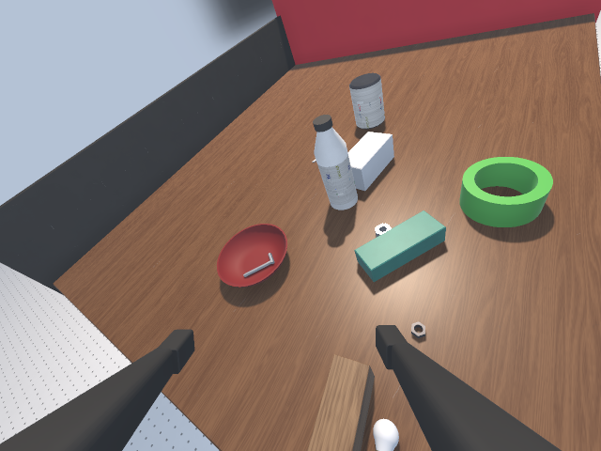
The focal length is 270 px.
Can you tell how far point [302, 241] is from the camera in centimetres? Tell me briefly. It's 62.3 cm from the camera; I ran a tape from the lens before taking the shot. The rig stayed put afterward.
Point [302, 241] is at a depth of 62.3 cm.
